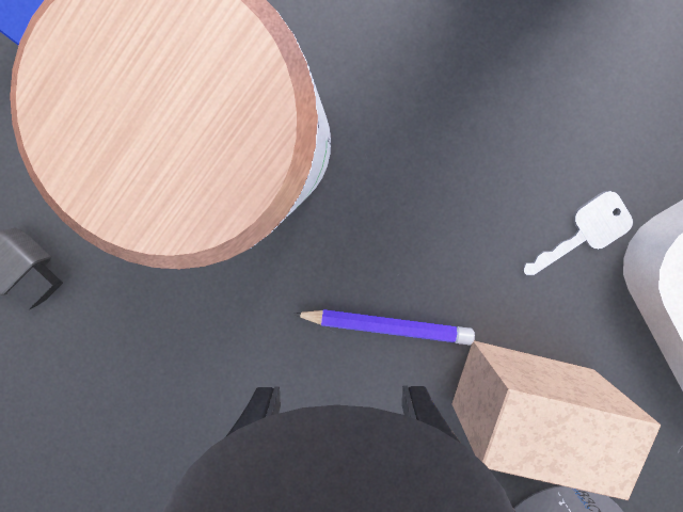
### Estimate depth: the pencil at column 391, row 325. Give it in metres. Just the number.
0.223

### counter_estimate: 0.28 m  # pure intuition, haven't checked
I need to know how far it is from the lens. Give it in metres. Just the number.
0.223

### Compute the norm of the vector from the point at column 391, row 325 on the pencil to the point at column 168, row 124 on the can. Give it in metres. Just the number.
0.155

